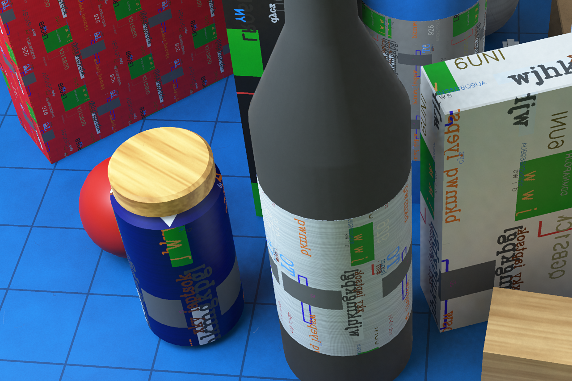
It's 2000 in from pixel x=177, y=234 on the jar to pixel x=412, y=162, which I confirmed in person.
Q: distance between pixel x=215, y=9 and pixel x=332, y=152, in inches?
Approximately 12.5 in.

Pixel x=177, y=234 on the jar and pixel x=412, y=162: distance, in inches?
About 7.2 in, going by the photo. Is 2000 in a typo?

